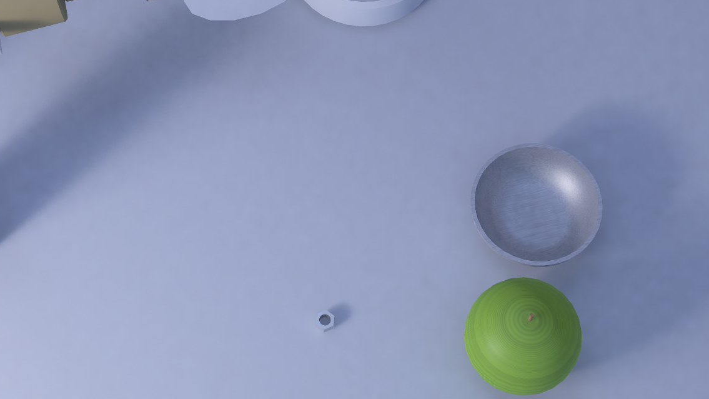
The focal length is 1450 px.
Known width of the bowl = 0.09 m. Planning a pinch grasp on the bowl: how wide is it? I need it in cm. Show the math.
True span ≈ 9.0 cm, as given
Answer: 9.0 cm
